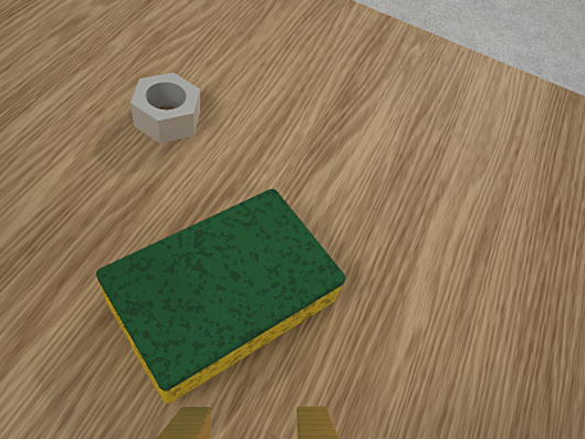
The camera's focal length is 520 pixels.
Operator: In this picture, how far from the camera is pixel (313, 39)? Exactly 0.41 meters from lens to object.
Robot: 0.41 meters
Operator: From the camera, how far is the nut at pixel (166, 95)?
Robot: 0.34 meters
